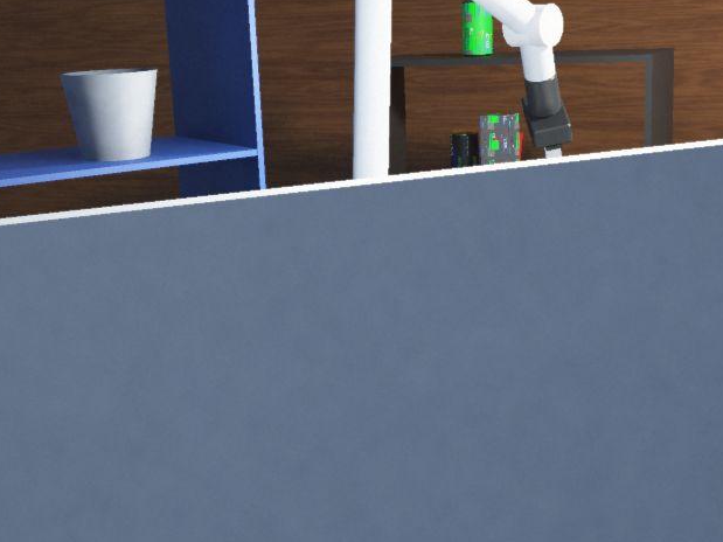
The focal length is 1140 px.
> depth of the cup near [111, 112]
987 mm
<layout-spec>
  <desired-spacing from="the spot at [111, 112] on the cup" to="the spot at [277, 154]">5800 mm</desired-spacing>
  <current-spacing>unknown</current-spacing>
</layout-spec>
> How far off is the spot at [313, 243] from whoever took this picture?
649 mm
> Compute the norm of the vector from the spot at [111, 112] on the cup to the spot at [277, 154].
2816 mm
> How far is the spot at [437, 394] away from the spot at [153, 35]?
3387 mm
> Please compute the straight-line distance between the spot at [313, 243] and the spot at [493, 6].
823 mm
